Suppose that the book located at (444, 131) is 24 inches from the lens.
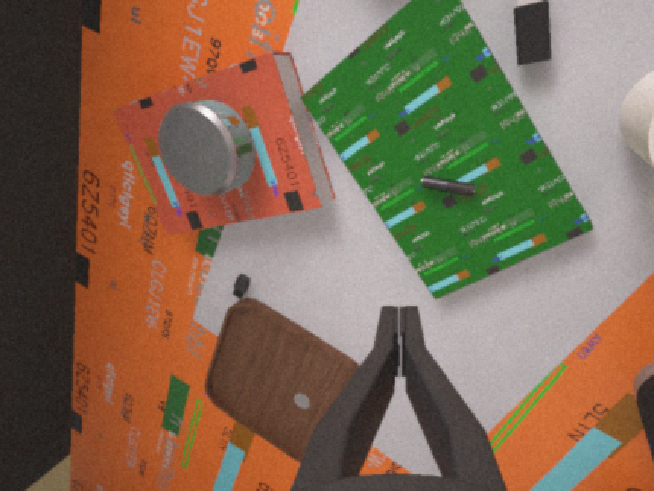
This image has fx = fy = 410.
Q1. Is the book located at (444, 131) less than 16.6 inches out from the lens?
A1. No

